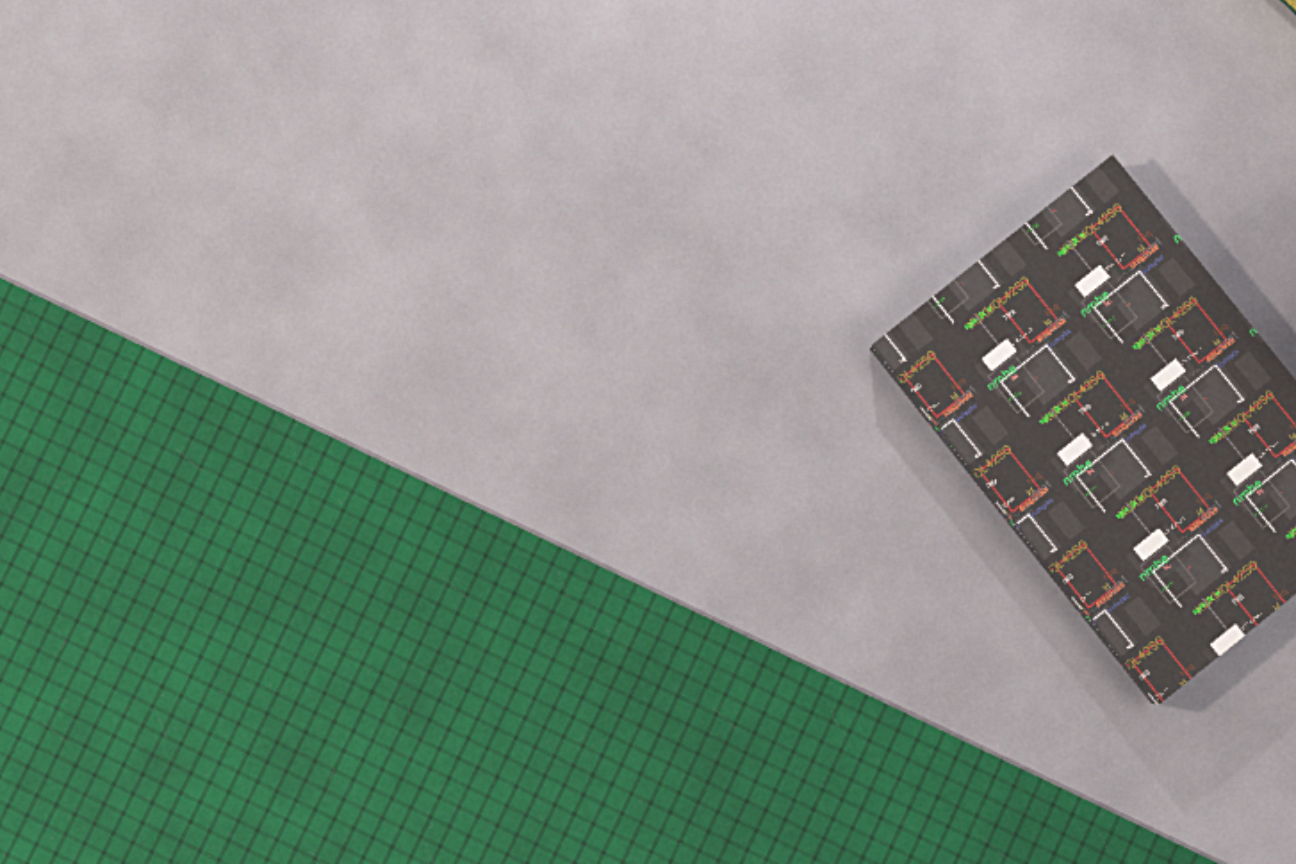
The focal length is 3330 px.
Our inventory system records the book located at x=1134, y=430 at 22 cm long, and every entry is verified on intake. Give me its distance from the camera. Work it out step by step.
Physical size = 22.0 cm, as given
Edges: (991, 251), (1278, 608)
Apparent size = sqrt((1278 - 991)^2 + (608 - 251)^2) = 458 px
Distance from the camera = focal length * physical size / apparent size = 3330 * 22.0 / 458 = 160.0 cm
